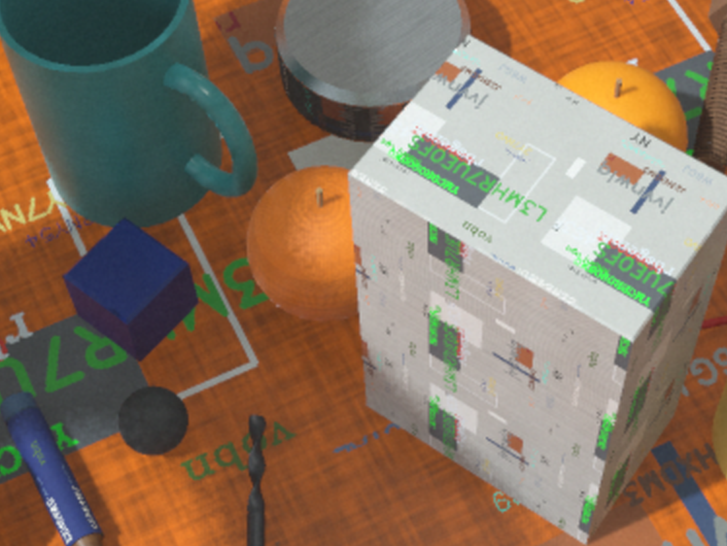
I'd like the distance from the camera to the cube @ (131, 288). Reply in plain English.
The depth of the cube @ (131, 288) is 635 mm.
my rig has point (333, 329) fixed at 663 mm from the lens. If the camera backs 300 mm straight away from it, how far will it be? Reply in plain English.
That comes to 963 mm.
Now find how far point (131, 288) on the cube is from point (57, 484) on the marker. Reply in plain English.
As the crow flies, point (57, 484) on the marker to point (131, 288) on the cube is 80 mm.
